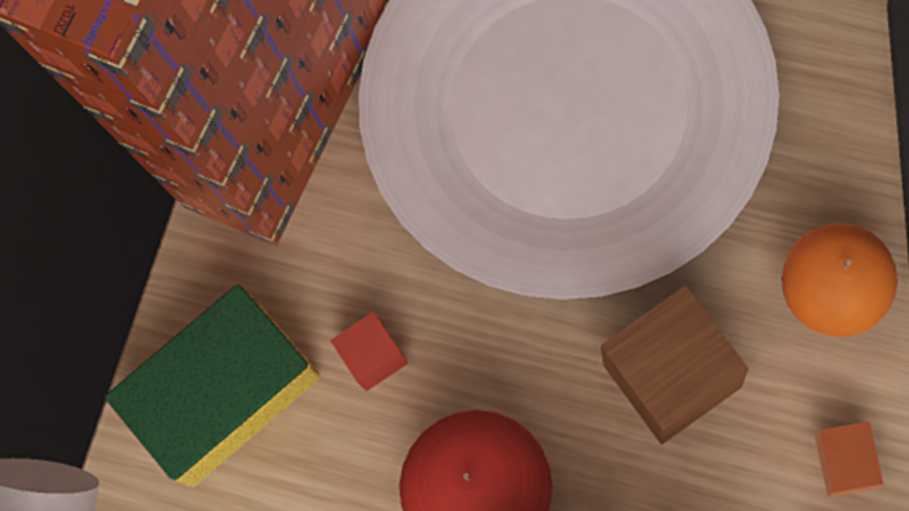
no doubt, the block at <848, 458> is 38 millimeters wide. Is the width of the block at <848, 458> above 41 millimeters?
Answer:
no
